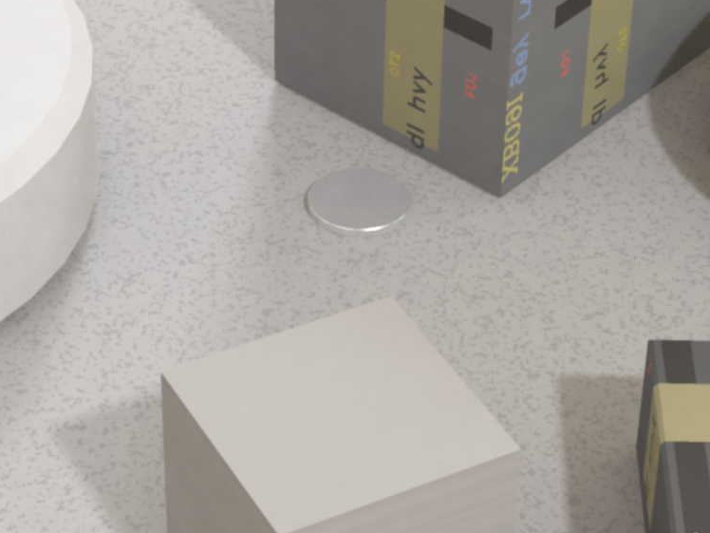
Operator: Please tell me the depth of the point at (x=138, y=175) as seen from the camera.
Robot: 21.6 in
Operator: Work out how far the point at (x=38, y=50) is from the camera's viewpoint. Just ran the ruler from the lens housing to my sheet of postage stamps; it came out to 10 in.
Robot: 20.5 in
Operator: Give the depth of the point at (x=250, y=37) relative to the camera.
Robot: 23.2 in
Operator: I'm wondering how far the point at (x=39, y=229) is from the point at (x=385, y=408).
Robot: 4.1 in
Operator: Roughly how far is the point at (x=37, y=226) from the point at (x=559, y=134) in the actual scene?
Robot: 4.5 in
